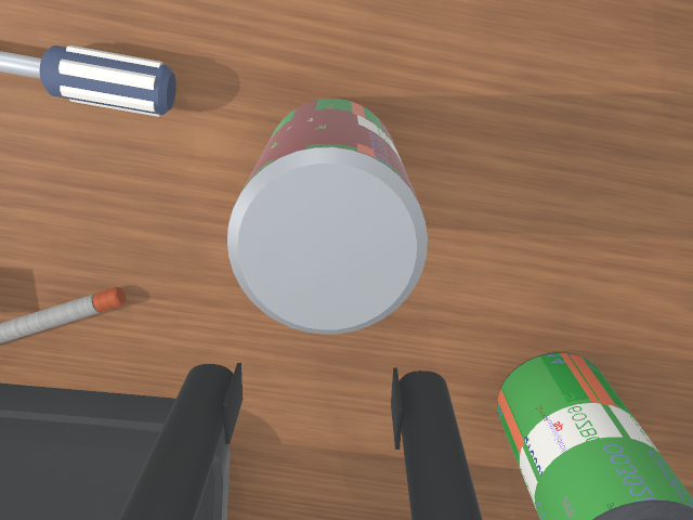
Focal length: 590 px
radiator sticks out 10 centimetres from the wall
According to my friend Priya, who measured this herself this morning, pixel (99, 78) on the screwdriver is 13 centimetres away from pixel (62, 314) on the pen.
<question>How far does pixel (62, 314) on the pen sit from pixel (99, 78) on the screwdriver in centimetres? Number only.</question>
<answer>13</answer>
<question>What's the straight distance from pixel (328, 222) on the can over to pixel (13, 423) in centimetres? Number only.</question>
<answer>27.7</answer>
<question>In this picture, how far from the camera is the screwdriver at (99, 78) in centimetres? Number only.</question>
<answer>25.3</answer>
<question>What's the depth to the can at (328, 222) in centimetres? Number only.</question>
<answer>17.9</answer>
